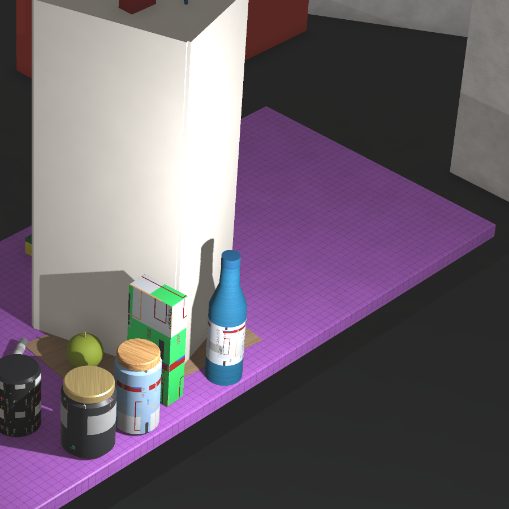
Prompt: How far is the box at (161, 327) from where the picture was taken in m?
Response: 3.24 m or so.

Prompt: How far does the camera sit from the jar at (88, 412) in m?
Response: It's 3.14 m away.

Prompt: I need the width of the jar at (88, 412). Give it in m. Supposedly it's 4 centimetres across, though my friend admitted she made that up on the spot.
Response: Around 0.08 m across.

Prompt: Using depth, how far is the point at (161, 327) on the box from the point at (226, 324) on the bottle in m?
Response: Just about 0.12 m.

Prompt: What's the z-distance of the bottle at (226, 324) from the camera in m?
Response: It's roughly 3.29 m from the lens.

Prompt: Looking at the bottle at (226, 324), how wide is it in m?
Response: 0.06 m, roughly.

